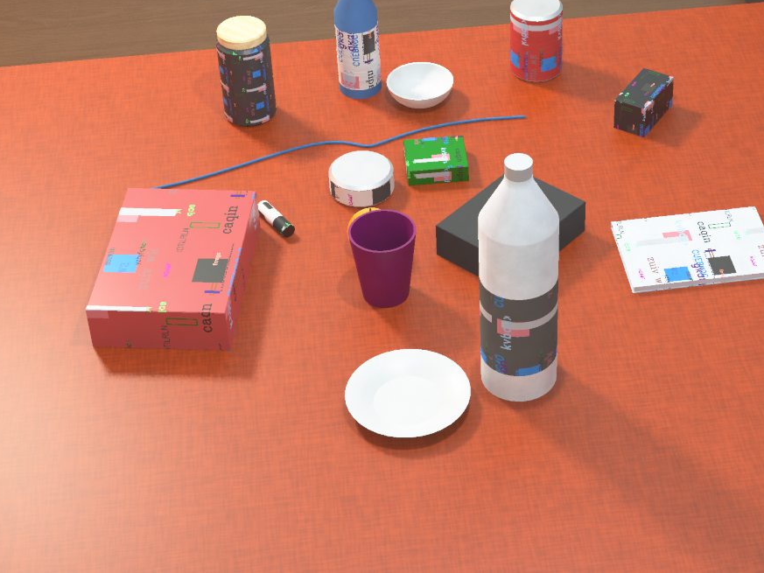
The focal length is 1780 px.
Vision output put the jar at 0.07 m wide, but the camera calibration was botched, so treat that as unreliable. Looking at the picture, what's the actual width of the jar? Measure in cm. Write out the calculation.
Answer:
Distance from the camera ≈ 241.6 cm
Edges: (220, 74), (271, 68)
Size in the image = sqrt((271 - 220)^2 + (74 - 68)^2) = 51 px
Physical size = distance from the camera * size in the image / focal length = 241.6 * 51 / 1780 = 6.9 cm
